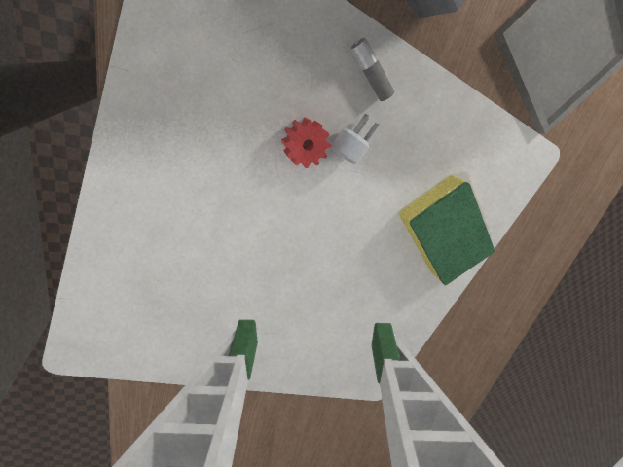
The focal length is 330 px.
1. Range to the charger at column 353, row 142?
27.9 centimeters
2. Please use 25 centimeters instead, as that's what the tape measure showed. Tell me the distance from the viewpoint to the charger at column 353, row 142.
25 centimeters
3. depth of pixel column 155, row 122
23 centimeters
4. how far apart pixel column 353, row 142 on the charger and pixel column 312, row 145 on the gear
3.1 centimeters
